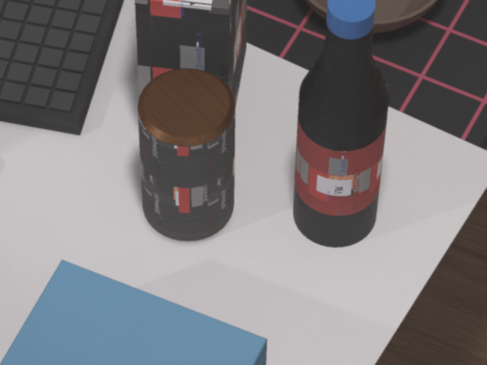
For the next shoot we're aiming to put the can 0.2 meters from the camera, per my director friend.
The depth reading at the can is 1.4 meters.
